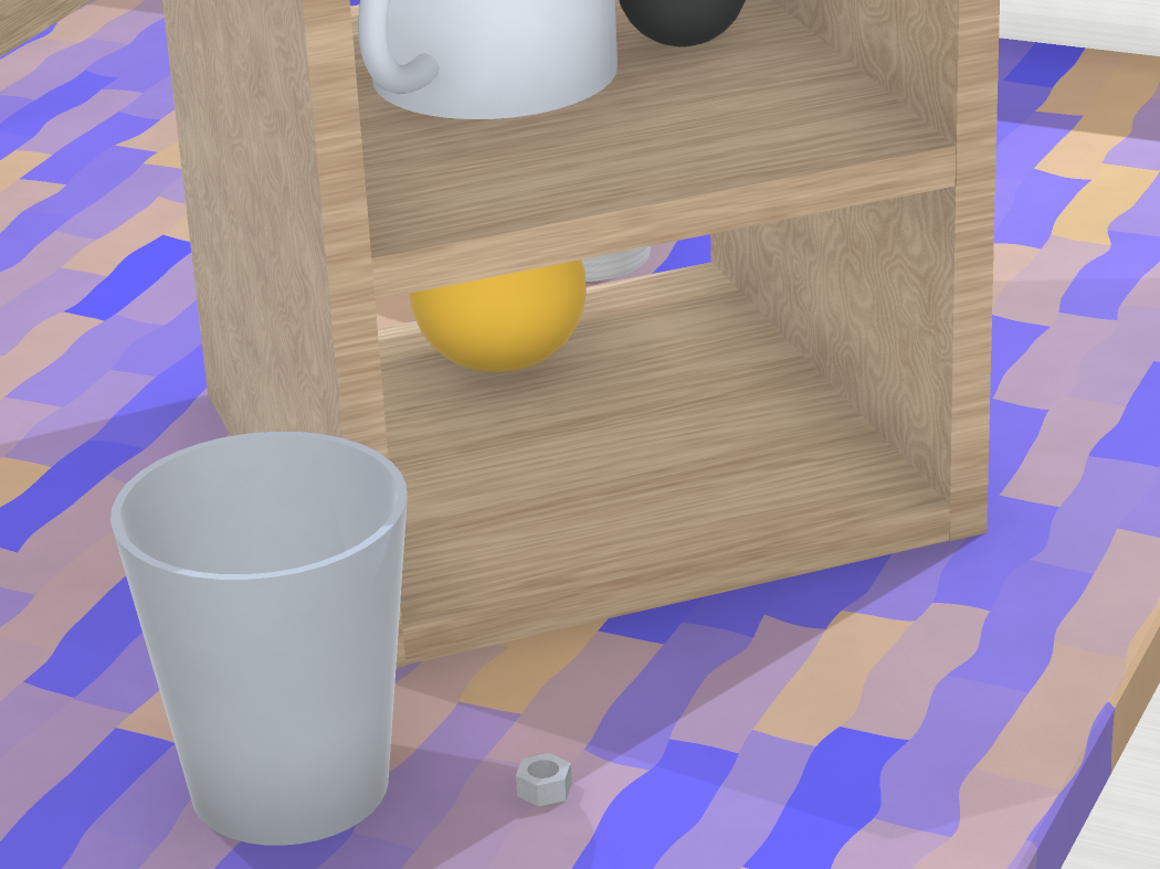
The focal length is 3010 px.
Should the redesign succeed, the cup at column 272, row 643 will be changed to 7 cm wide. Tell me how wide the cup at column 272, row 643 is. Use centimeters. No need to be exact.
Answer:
about 8 cm
